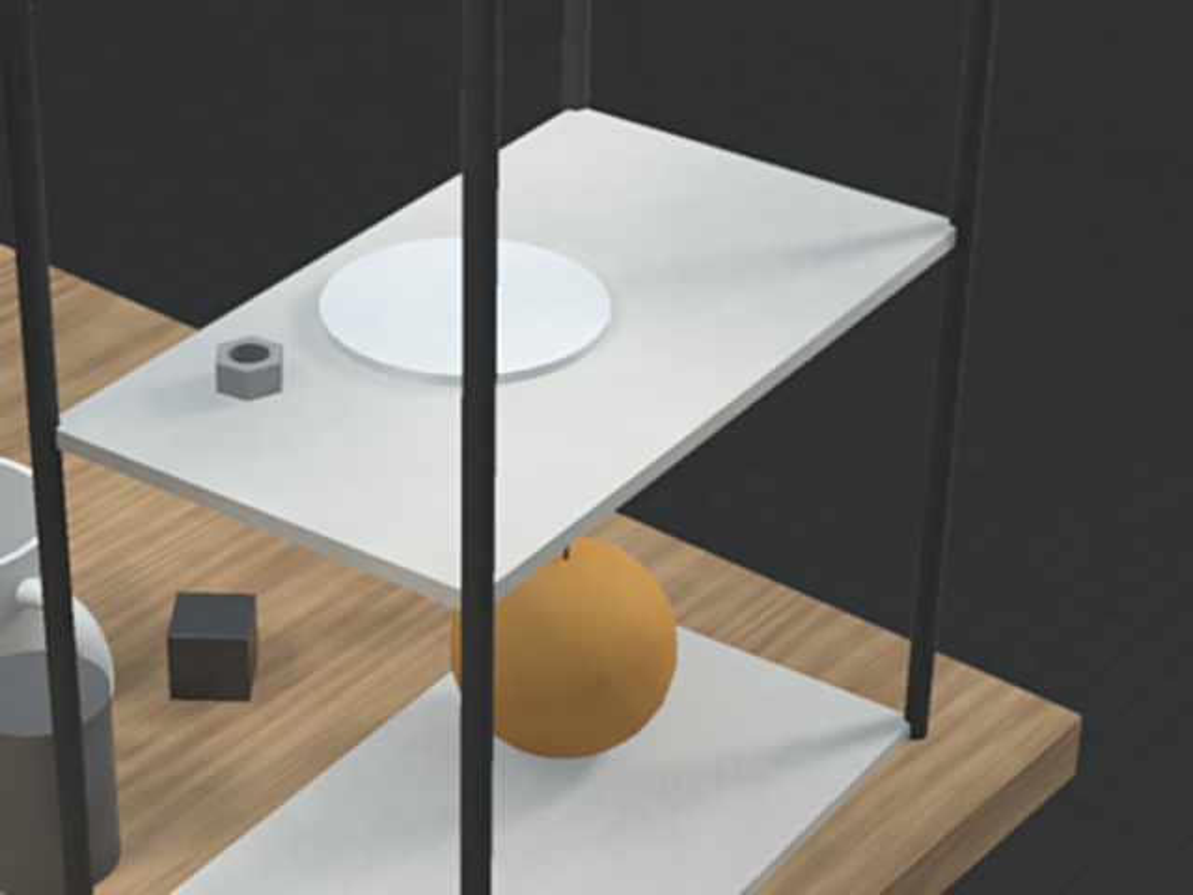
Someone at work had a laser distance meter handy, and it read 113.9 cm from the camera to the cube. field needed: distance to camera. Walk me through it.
Distance from the camera ≈ 113.9 cm (given)
There's nothing to calculate: the depth is 113.9 cm.
